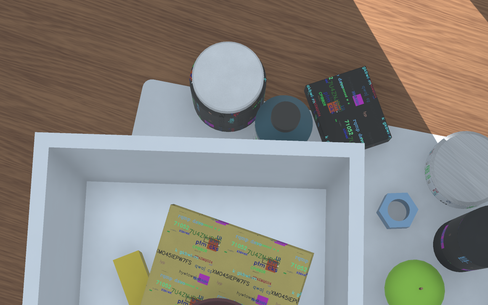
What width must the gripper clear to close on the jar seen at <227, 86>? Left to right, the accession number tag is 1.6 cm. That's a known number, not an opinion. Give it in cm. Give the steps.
Distance from the camera ≈ 98.2 cm
Edge pixels: (190, 86), (265, 86)
Size in the image = 265 − 190 = 75 px
Focal length ≈ 920 px
Actual size = distance from the camera × size in the image / focal length = 98.2 × 75 / 920 = 8.0 cm
